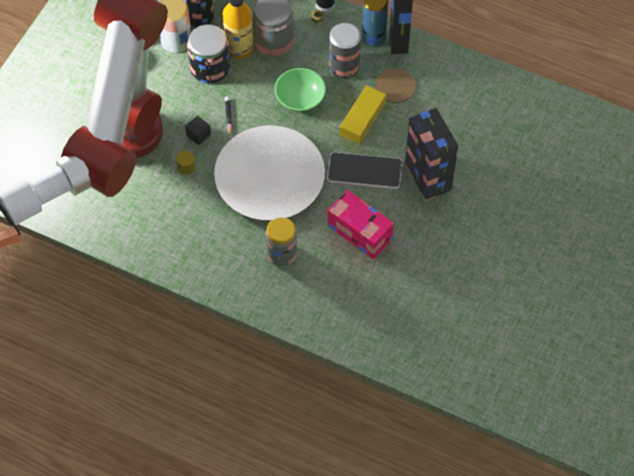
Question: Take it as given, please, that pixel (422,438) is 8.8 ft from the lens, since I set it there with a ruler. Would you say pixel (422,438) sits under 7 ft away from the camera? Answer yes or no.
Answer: no

